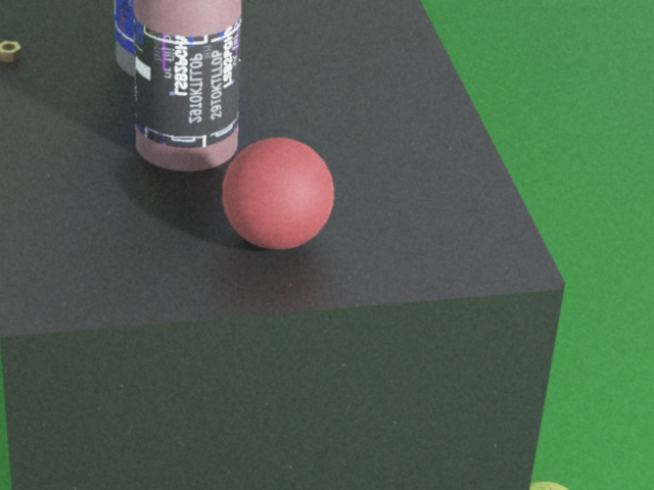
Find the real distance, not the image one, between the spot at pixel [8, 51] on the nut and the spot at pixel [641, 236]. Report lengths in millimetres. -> 1305 mm
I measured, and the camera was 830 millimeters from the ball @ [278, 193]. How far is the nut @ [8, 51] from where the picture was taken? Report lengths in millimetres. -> 1002 mm
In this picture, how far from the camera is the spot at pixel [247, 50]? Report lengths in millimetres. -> 1032 mm
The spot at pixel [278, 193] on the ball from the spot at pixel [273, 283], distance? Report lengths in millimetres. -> 47 mm
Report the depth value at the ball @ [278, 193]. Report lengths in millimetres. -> 830 mm
